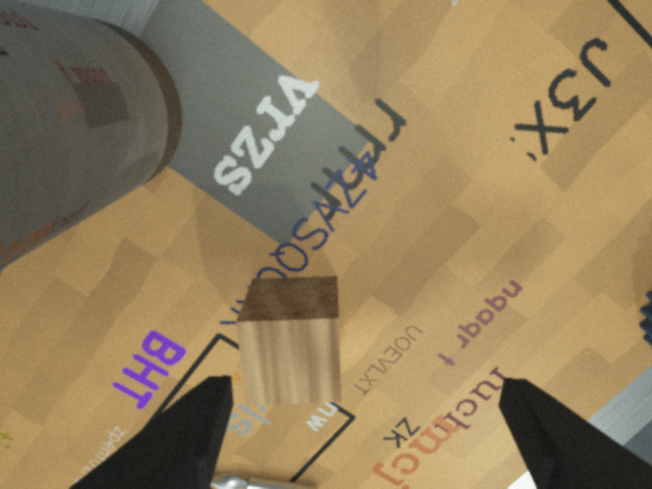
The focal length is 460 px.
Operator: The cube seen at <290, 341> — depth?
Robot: 15 cm.
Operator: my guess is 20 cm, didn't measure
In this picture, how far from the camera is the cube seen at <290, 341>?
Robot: 15 cm.
